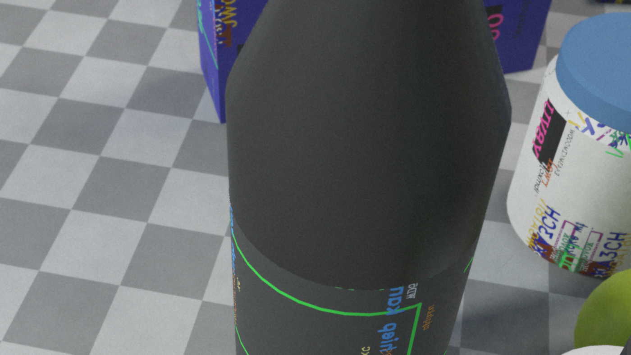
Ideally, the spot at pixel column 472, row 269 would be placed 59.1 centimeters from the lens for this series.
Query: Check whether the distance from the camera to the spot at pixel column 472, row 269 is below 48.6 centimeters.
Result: Yes.
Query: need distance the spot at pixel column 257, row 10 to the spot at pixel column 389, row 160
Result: 26.3 centimeters.
